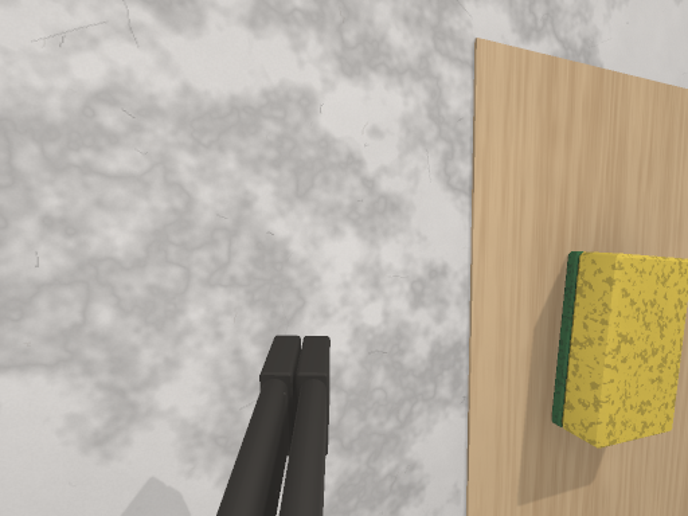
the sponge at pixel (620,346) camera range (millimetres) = 174
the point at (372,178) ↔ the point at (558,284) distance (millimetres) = 132
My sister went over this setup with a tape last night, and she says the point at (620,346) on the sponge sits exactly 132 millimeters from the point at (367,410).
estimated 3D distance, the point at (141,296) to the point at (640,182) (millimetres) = 277
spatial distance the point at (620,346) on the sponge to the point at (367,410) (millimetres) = 132
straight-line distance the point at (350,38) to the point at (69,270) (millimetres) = 134
